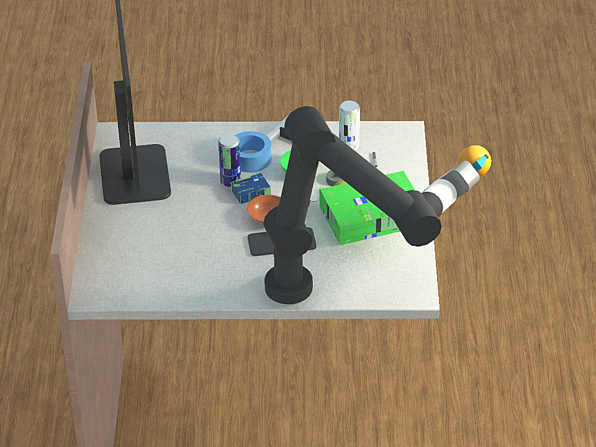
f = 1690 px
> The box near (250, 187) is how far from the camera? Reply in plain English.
Around 13.8 ft.
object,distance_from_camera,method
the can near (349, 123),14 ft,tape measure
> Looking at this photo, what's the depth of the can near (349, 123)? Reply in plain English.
Based on your figure, 14 ft.
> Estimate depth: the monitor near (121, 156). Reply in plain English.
Depth: 13.8 ft.
